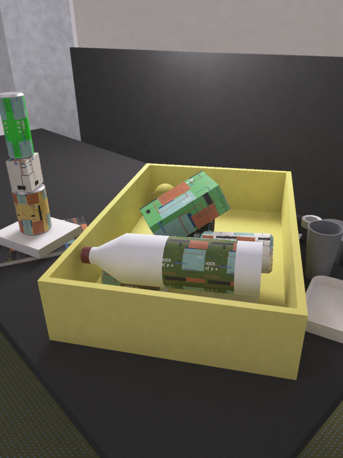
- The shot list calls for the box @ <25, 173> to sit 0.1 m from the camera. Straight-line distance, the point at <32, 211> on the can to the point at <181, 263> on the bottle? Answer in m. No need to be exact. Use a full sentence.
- The distance from the point at <32, 211> on the can to the point at <181, 263> on the bottle is 0.44 m.
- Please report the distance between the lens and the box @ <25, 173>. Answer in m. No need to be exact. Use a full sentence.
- The scene depth at the box @ <25, 173> is 0.85 m.
